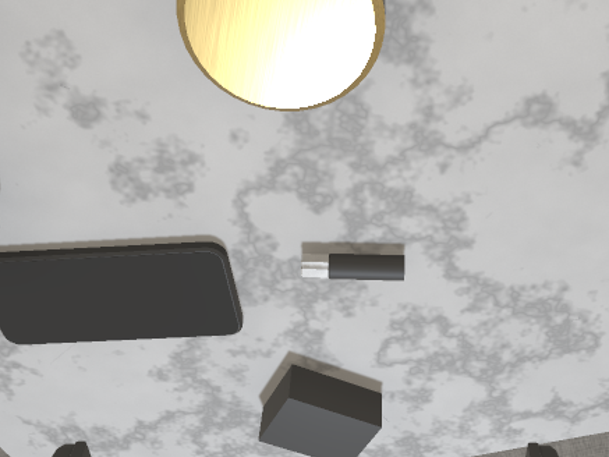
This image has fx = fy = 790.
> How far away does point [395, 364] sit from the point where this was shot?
50.2 centimeters
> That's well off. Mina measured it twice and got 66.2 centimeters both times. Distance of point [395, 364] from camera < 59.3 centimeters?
no
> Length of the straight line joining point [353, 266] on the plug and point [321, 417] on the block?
15.4 centimeters
